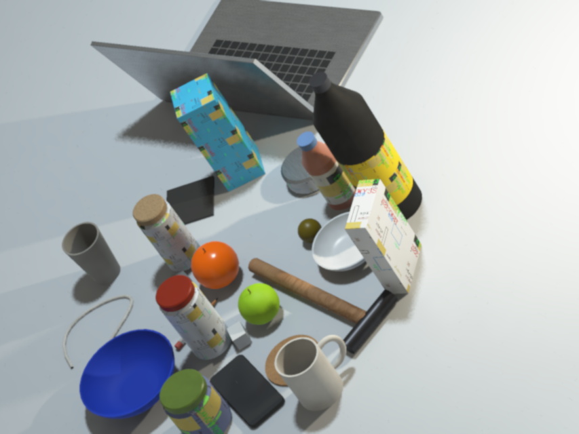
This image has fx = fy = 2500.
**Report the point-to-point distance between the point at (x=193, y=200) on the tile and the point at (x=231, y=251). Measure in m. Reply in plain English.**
My estimate is 0.21 meters.

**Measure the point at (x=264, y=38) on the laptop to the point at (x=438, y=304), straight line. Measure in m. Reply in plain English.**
That's roughly 0.76 meters.

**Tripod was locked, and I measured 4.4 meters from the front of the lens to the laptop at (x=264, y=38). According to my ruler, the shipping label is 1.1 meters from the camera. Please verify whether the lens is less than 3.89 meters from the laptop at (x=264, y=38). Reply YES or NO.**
NO

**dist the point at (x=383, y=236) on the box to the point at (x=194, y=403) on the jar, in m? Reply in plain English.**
I get 0.39 meters.

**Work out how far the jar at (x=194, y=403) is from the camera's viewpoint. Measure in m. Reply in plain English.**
That's 3.81 meters.

